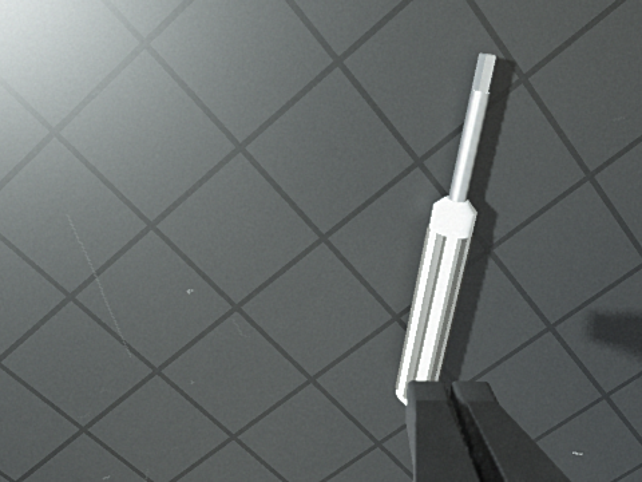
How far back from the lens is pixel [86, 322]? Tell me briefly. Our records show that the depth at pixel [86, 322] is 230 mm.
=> The answer is 230 mm.
